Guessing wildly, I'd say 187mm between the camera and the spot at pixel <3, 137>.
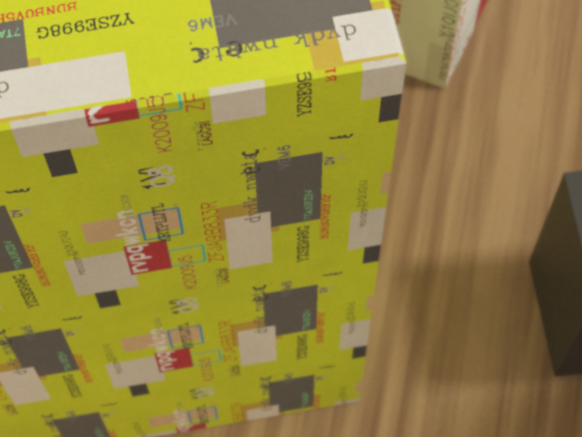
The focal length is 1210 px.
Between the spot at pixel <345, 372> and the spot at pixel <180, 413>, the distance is 41mm.
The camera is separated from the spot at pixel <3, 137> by 170mm.
